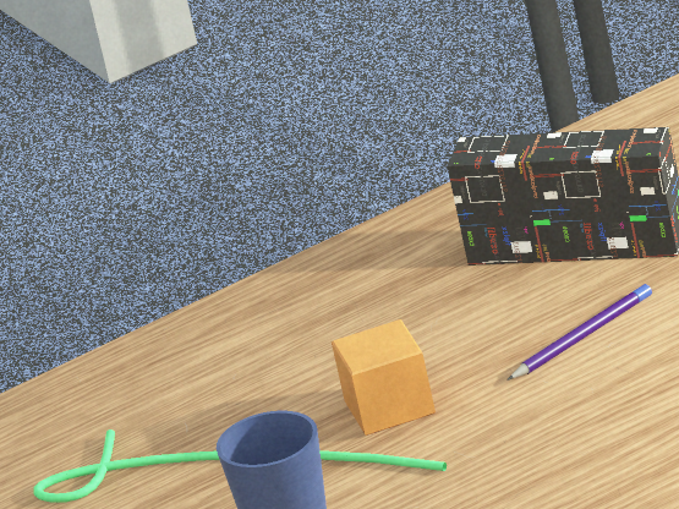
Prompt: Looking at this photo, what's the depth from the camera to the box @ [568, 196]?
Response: That's 4.4 m.

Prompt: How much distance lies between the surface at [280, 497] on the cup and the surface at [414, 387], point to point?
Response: ~0.2 m

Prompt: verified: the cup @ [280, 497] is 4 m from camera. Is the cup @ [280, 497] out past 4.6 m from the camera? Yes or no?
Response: no

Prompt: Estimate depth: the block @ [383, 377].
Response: It's 4.2 m away.

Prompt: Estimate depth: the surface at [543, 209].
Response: The depth is 4.3 m.

